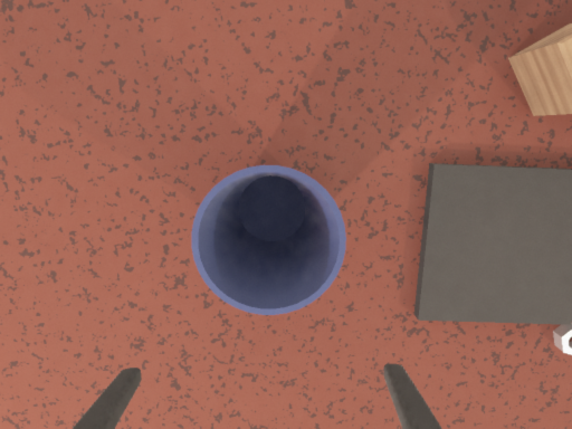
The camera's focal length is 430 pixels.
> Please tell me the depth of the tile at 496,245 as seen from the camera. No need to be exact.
11 inches
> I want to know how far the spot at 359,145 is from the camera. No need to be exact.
11 inches
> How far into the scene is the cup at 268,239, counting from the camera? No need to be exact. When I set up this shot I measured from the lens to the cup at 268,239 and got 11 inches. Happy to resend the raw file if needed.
11 inches
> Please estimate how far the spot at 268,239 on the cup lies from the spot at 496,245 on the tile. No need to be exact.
6 inches
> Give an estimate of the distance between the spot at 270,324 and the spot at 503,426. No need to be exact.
7 inches
